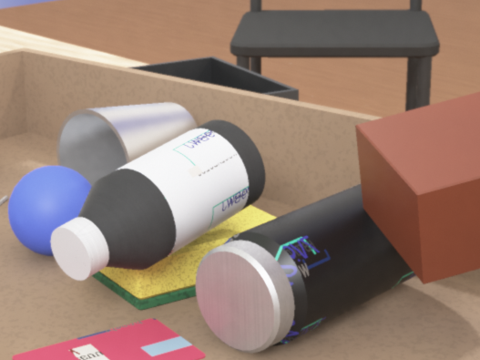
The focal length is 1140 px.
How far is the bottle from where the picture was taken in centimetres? 59.3 centimetres
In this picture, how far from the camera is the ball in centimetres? 68.7 centimetres
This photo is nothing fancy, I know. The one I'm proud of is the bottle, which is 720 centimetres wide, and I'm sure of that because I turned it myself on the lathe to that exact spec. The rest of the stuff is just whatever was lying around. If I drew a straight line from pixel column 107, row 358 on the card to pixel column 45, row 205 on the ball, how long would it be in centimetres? 13.5 centimetres
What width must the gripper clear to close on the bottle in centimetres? I think there's been a mix-up: it looks like 5.2 centimetres, not 720 centimetres.
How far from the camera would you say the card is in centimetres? 58.1 centimetres
